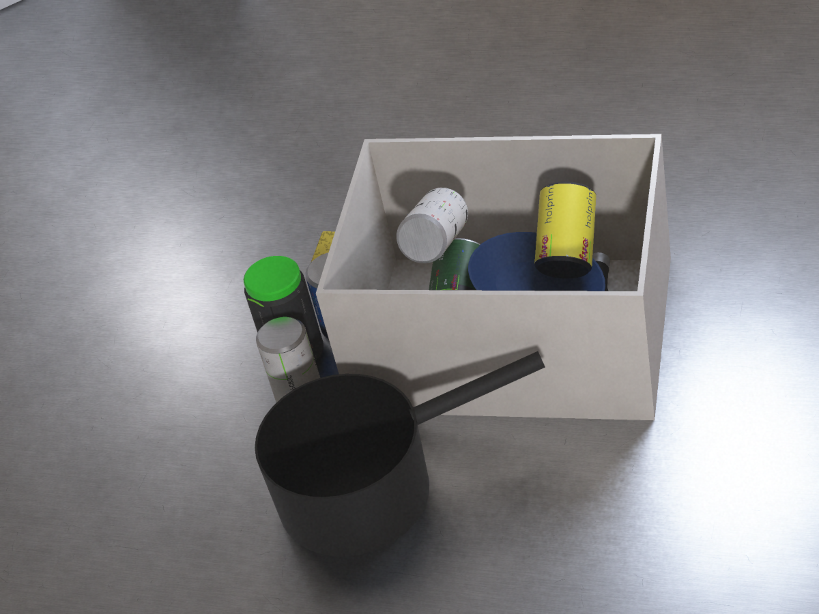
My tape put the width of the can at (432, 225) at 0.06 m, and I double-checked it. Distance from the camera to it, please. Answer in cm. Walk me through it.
Physical span = 6.0 cm (given)
Edge pixels: (413, 209), (451, 241)
Apparent span = √((451 − 413)² + (241 − 209)²) = 50 px
Focal length ≈ 1600 px
Depth = focal length × physical span ÷ apparent span = 1600 × 6.0 ÷ 50 = 192.0 cm
